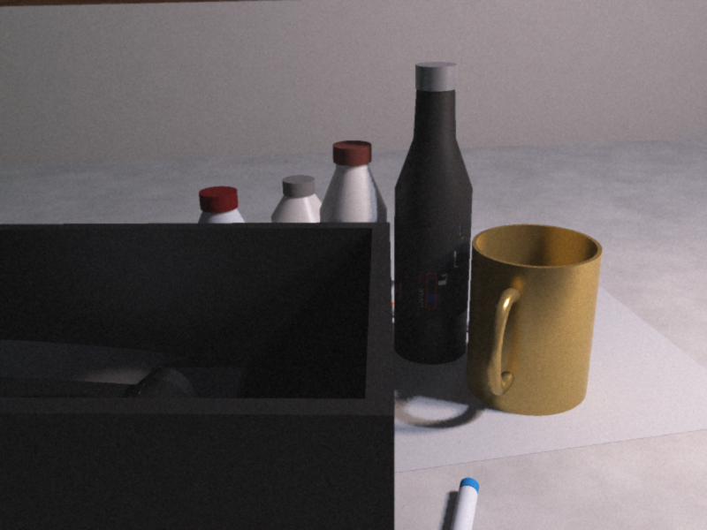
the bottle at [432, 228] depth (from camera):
56.3 centimeters
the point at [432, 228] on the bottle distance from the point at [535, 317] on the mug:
10.5 centimeters
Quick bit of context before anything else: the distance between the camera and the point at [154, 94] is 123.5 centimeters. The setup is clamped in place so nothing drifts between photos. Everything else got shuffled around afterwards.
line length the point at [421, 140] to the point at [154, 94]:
79.7 centimeters
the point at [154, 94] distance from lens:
123.5 centimeters
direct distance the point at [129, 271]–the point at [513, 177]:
70.2 centimeters
